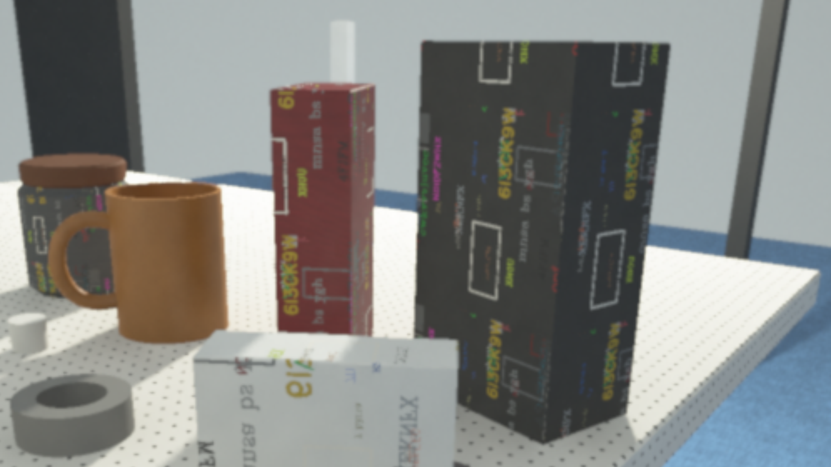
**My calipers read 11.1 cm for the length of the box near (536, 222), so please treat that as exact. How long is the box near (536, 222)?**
11.1 cm

